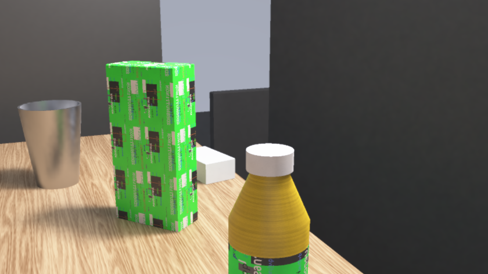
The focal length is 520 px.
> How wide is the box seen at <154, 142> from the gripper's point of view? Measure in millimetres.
98 millimeters
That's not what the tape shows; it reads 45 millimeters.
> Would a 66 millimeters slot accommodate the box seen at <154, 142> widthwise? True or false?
True
